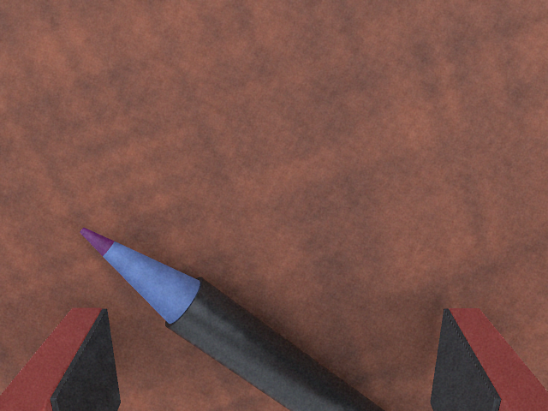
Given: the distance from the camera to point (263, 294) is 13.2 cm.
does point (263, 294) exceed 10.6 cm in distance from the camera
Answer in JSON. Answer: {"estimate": true}
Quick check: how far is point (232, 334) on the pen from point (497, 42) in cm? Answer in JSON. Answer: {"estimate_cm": 9}
